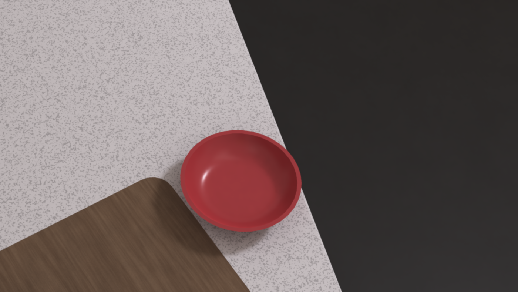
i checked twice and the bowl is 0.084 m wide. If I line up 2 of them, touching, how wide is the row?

Going by the figure you gave, it's 0.168 m.

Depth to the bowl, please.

0.663 m.

